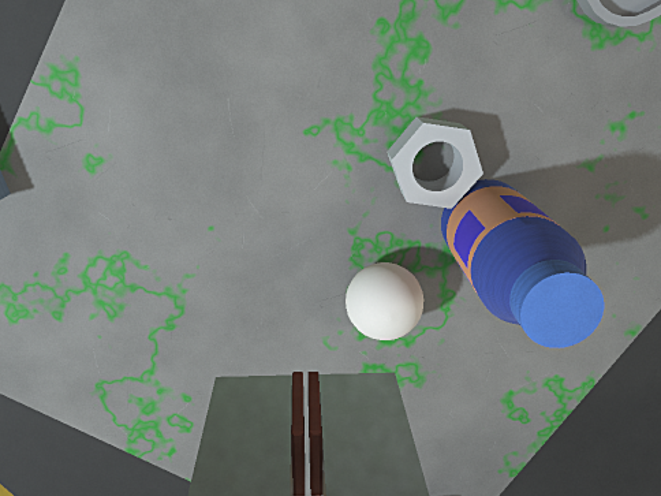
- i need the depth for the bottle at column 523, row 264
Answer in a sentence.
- The distance between the lens and the bottle at column 523, row 264 is 24 cm.
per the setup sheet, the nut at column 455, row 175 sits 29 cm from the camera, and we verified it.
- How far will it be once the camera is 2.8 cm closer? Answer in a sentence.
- Going by the figure you gave, it's 26.2 cm.
